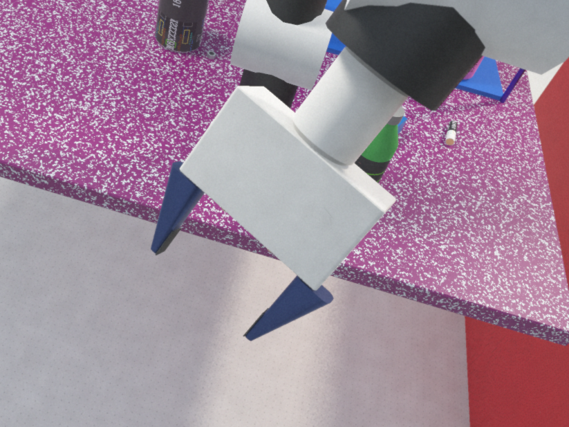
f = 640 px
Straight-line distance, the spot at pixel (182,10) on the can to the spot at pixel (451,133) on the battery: 46 cm.
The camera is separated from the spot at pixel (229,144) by 34 cm.
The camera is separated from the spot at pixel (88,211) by 173 cm.
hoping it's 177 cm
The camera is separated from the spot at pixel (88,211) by 173 cm.
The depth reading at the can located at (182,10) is 94 cm.
